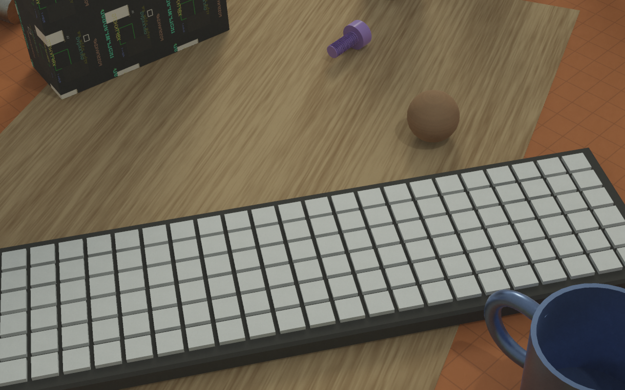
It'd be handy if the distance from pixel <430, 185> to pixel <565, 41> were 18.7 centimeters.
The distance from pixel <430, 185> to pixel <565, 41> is 23.6 centimeters.
